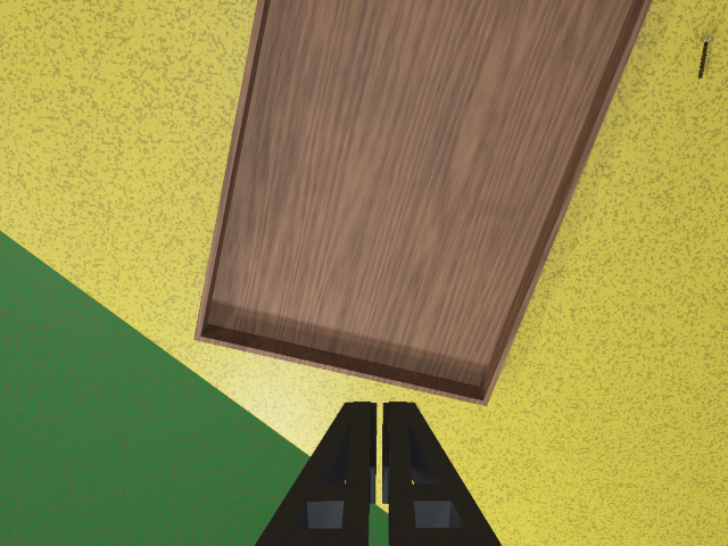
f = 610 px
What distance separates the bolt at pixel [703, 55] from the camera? 34.1 cm
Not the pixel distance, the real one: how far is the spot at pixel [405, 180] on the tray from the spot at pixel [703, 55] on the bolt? 18.8 cm
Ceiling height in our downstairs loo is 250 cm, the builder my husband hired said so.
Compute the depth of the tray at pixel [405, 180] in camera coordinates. 37.3 cm
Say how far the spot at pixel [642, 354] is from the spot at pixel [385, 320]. 18.6 cm
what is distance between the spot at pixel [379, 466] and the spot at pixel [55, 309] 123.6 cm
